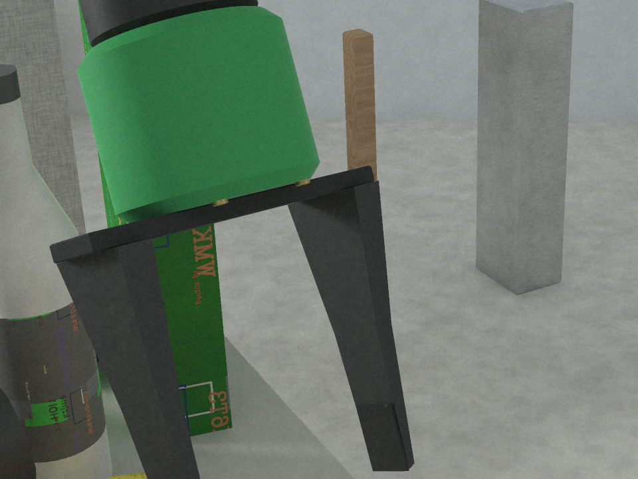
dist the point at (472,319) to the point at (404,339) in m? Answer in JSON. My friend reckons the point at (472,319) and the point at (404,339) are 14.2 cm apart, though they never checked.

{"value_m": 0.171}

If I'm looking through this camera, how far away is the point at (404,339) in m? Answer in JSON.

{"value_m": 2.502}

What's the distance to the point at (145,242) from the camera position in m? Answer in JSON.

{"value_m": 0.345}

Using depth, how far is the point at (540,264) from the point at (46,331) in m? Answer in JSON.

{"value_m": 2.003}

